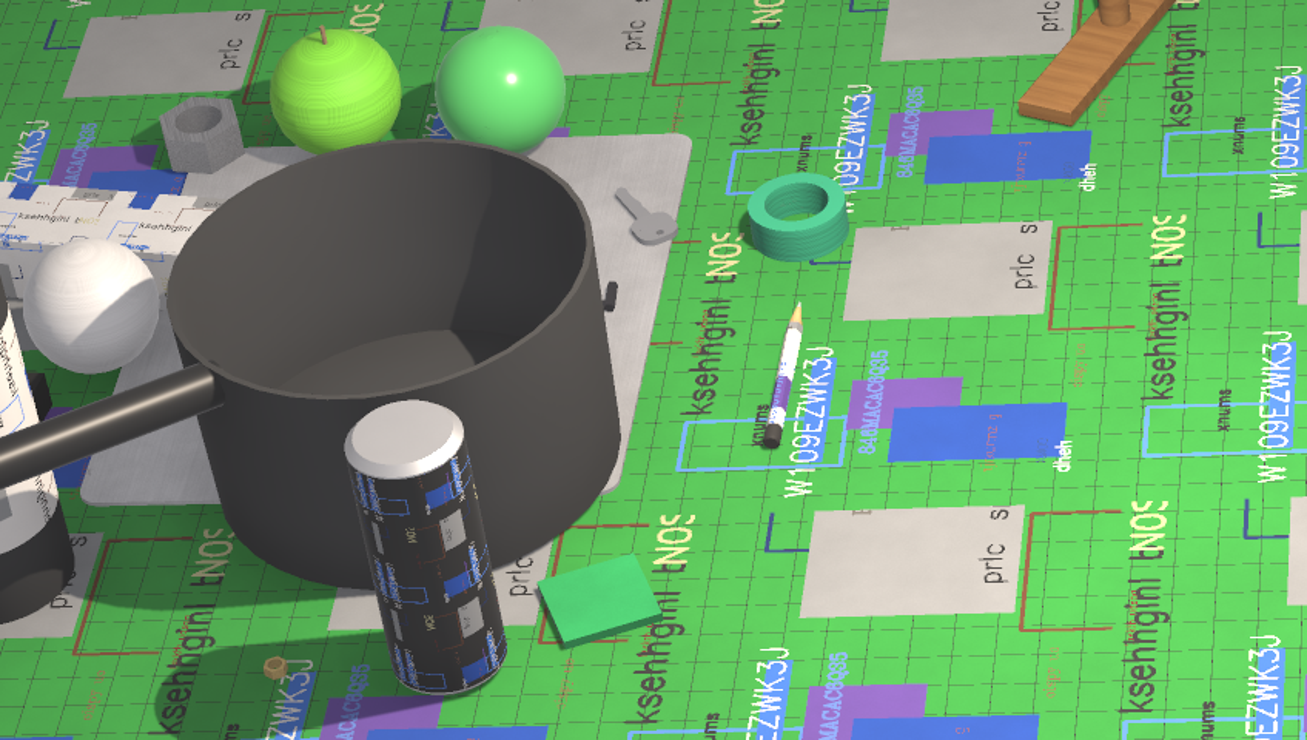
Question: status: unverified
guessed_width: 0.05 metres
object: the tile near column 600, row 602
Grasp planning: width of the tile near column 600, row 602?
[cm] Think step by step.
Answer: Distance from the camera ≈ 239.1 cm
Opposite edges: (551, 615), (650, 586)
Size in the image = √((650 − 551)² + (615 − 586)²) = 103 px
Focal length ≈ 5250 px
Actual size = distance from the camera × size in the image ÷ focal length = 239.1 × 103 ÷ 5250 = 4.7 cm
